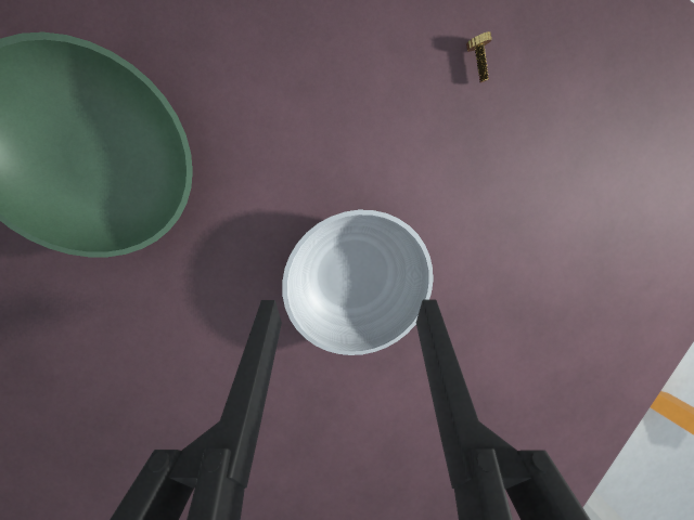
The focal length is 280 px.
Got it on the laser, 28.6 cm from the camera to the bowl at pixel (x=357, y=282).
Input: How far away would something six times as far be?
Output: 171.6 cm
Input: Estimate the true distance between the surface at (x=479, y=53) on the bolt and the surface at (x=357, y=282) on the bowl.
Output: around 23.5 cm
